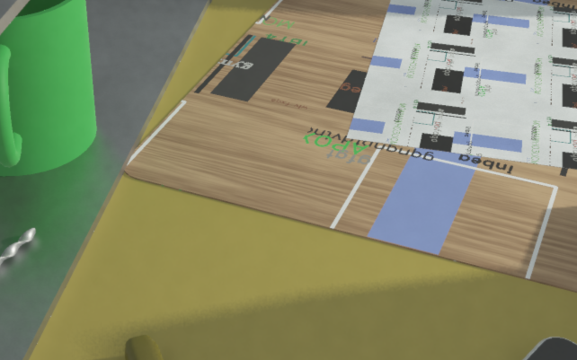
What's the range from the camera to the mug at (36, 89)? 545mm
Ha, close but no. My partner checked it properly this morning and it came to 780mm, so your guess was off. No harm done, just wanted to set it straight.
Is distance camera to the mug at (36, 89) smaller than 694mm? no
